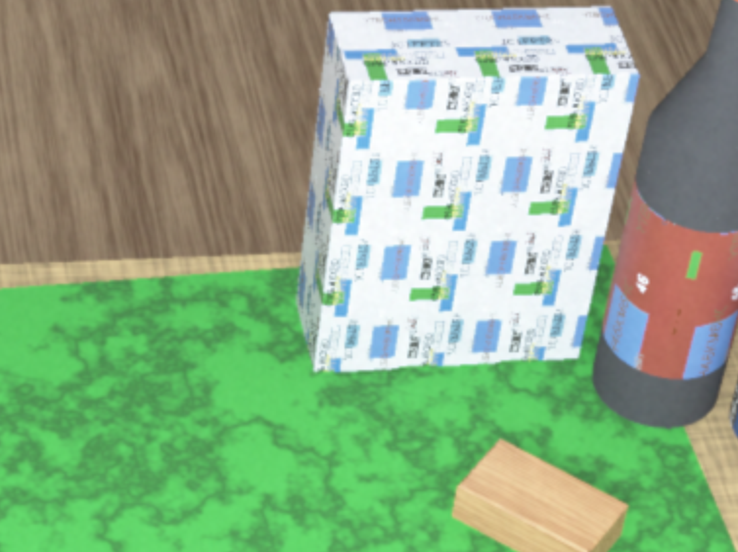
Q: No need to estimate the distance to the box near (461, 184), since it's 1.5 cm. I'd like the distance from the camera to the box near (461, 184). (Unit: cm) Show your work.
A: 1.5 cm can't be right, so I'll go by the picture.
True size: about 16.7 cm
Opposite edges: (312, 172), (610, 206)
Size in the image = sqrt((610 - 312)^2 + (206 - 172)^2) = 300 px
Focal length: about 2770 px
Depth = focal length * true size / size in the image = 2770 * 16.7 / 300 = 154.2 cm
